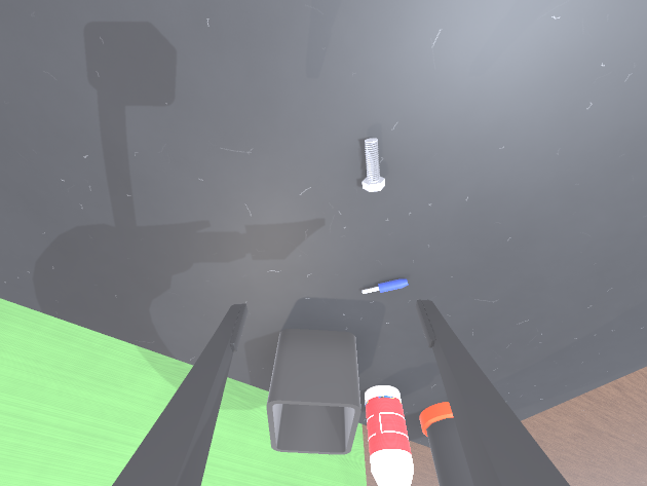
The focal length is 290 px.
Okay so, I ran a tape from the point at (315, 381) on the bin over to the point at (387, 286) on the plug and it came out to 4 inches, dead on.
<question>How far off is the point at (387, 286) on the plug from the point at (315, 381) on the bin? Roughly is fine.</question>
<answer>4 inches</answer>
